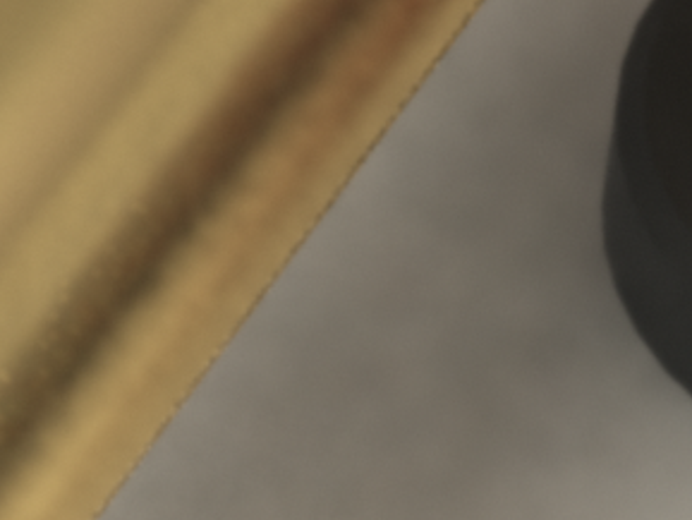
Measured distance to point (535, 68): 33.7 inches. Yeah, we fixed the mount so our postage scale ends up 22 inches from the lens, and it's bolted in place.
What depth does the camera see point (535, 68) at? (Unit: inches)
It's 33.7 inches, as stated.
